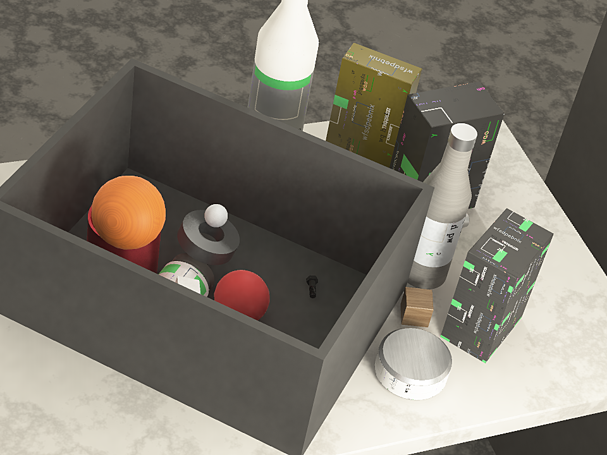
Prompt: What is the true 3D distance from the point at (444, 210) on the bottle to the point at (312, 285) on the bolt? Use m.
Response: 0.2 m.

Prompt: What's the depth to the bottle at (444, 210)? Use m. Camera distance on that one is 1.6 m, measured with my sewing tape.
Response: 1.6 m.

